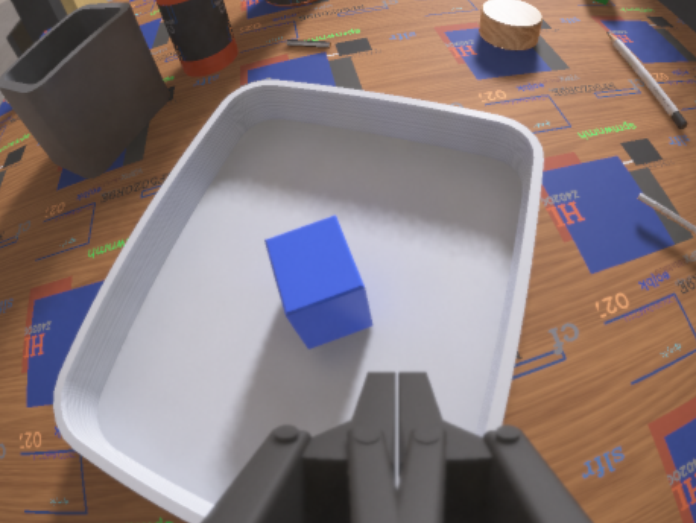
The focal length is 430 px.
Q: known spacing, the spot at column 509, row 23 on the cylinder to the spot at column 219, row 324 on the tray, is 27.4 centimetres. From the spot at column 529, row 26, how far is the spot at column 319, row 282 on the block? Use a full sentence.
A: Measured in 3D, the distance from the spot at column 319, row 282 on the block to the spot at column 529, row 26 is 24.8 centimetres.
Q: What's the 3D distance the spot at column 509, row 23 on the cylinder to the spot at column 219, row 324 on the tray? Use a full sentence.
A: The distance from the spot at column 509, row 23 on the cylinder to the spot at column 219, row 324 on the tray is 27.4 centimetres.
